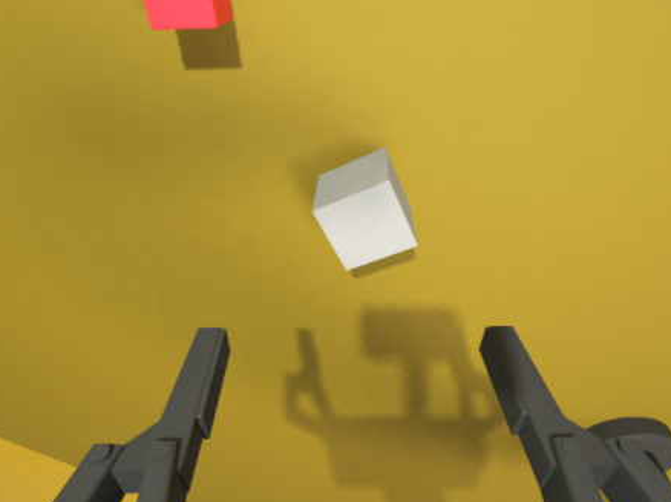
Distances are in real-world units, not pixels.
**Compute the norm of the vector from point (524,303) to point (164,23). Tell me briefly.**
Looks like 0.282 metres.

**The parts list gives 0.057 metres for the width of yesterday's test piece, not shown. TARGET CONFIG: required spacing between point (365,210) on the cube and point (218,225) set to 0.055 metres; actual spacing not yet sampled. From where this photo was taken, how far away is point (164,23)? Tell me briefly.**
0.186 metres from the camera.

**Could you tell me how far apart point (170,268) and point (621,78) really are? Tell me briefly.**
My estimate is 0.297 metres.

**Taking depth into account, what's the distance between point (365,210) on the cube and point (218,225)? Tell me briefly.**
Around 0.112 metres.

